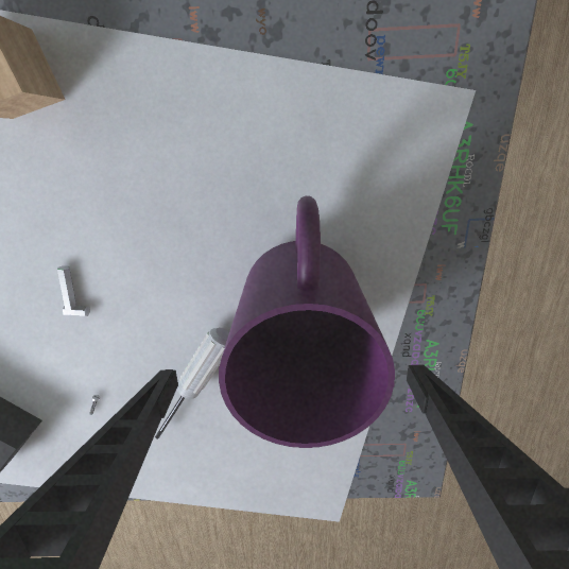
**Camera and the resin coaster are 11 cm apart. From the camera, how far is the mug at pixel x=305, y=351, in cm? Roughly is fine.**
25 cm.

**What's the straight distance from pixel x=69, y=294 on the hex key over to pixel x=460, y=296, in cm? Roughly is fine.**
About 28 cm, straight-line.

